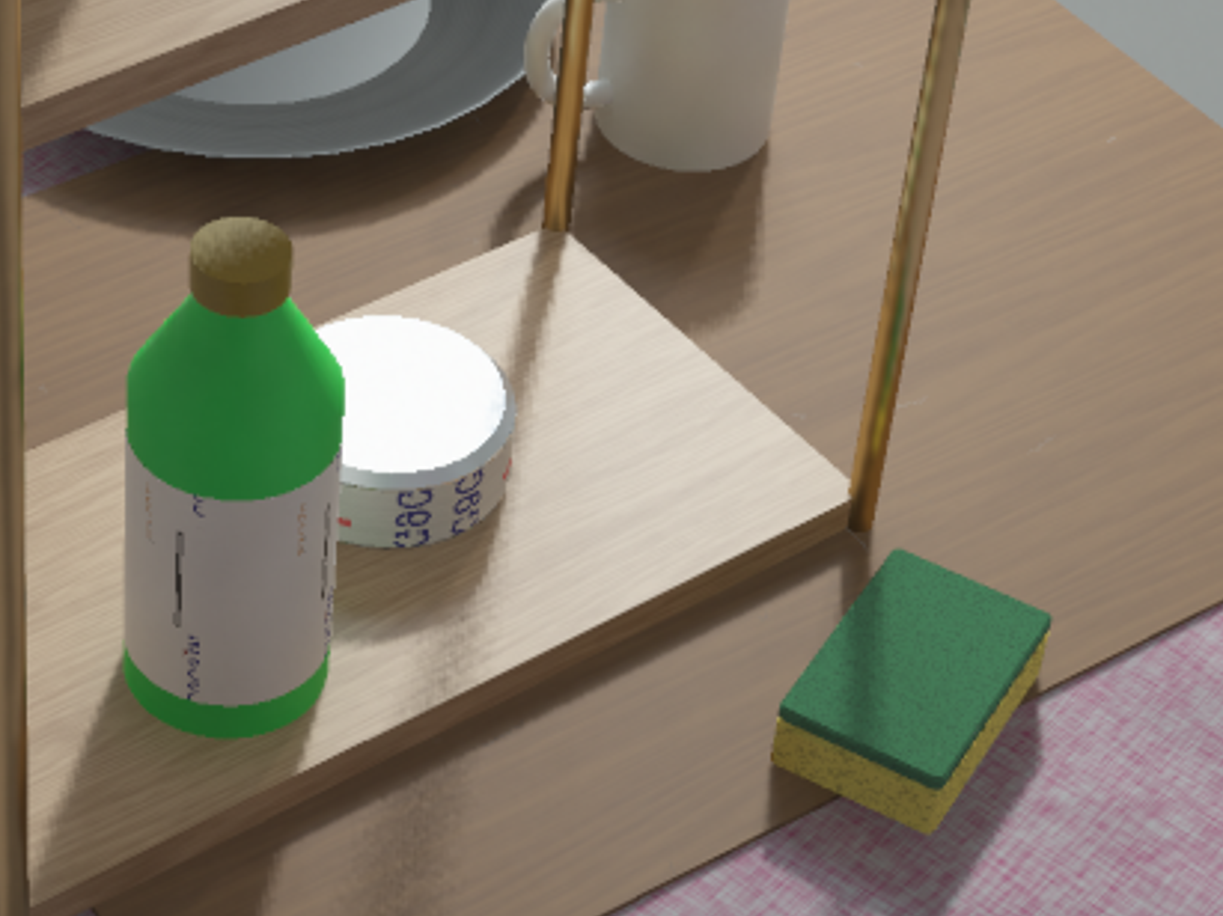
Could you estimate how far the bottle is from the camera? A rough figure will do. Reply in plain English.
I'd estimate 112 centimeters.
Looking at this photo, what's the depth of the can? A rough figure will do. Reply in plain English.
About 125 centimeters.
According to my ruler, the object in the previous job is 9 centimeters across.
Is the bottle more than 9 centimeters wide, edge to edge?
no
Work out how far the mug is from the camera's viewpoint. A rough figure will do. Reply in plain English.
Somewhere near 140 centimeters.
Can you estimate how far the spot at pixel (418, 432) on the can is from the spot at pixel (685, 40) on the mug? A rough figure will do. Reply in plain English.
Around 23 centimeters, point to point.
